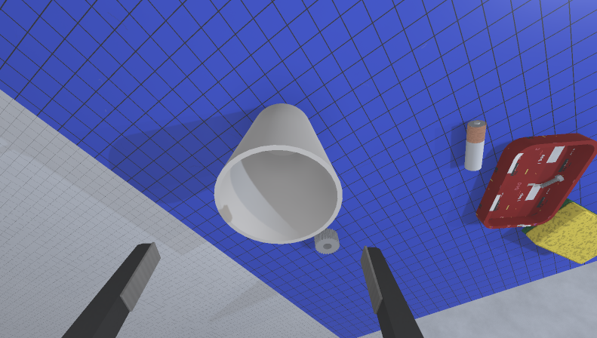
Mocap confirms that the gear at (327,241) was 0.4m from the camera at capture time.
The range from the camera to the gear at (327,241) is 0.4m.
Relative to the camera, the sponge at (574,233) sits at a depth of 0.39m.
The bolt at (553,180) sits 0.36m from the camera.
